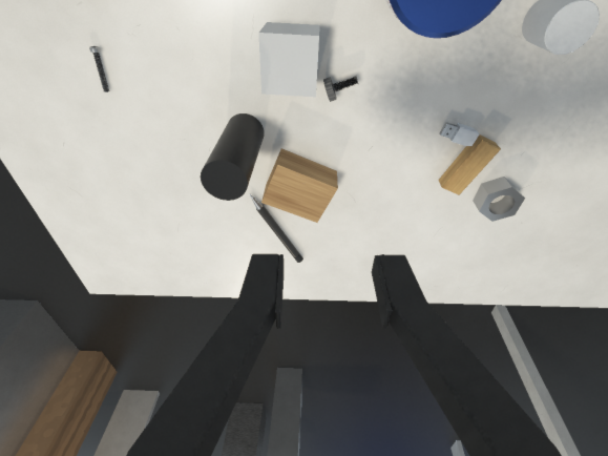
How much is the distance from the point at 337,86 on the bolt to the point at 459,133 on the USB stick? Around 122 mm
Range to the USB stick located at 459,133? Around 303 mm
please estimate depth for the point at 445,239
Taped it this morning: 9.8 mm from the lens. It looks closer to 400 mm, so I'd double-check that 9.8 mm.
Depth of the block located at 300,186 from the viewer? Around 322 mm
